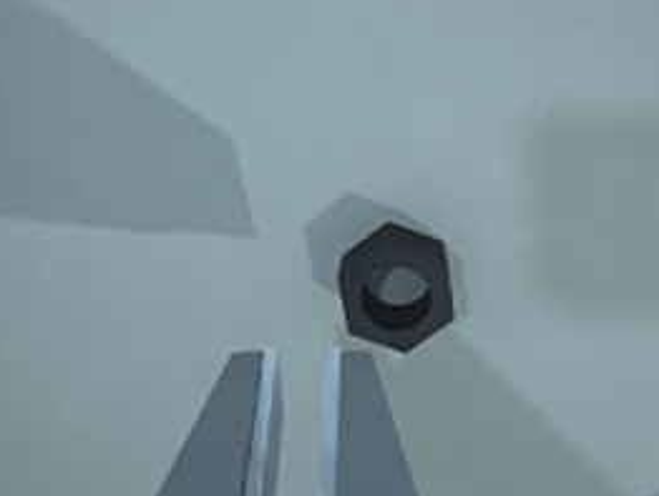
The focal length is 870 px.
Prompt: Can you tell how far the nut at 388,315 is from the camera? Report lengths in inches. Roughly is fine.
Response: About 6in

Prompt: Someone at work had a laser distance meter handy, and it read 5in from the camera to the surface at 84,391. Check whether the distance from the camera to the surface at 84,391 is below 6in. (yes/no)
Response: Yes

